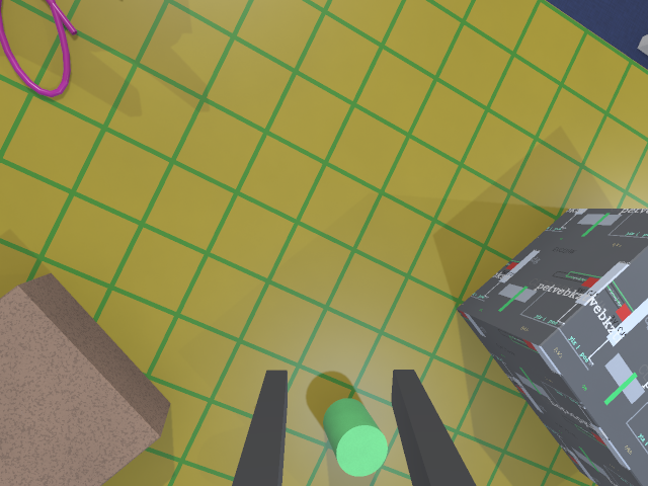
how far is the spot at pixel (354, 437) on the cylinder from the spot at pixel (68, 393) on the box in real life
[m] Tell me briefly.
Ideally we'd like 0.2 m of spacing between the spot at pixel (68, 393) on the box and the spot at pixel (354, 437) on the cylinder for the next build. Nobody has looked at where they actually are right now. Straight line: 0.173m.
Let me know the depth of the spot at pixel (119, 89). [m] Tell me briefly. Roughly 0.304m.
